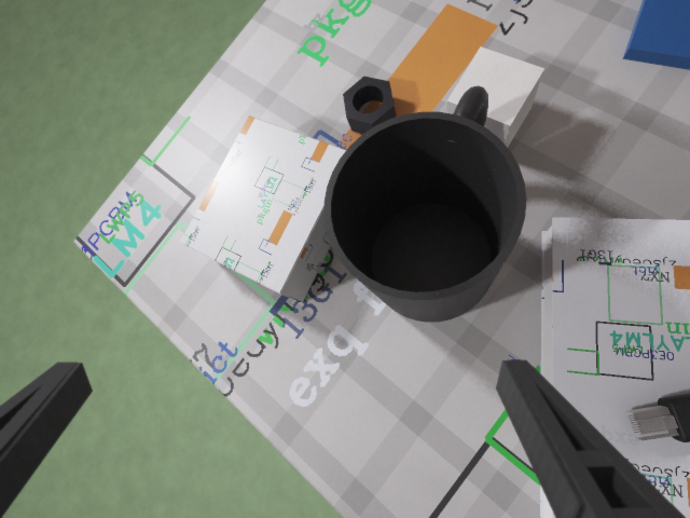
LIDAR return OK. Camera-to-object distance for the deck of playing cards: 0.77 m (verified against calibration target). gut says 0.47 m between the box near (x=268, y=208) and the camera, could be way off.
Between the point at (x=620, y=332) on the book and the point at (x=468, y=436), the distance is 0.094 m.
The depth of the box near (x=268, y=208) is 0.244 m.
